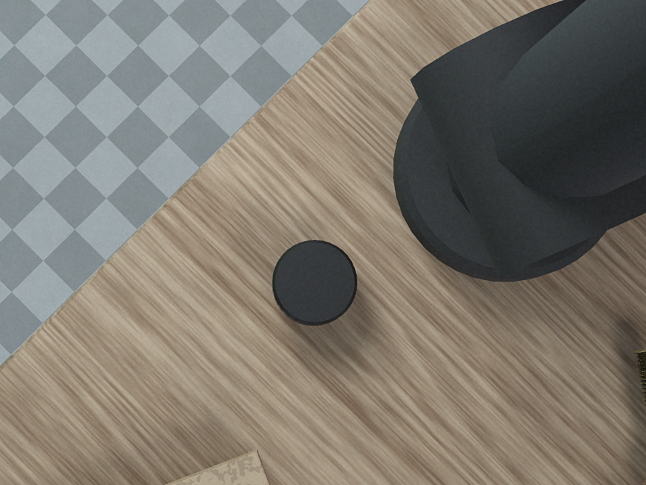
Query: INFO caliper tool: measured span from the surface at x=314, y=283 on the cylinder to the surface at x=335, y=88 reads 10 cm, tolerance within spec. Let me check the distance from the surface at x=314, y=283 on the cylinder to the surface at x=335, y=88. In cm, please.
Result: 10 cm
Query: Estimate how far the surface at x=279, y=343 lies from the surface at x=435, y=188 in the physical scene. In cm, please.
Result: 10.7 cm
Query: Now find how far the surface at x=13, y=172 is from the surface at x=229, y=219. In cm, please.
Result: 64.8 cm
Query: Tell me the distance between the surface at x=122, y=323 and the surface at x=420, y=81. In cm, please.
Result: 20.5 cm
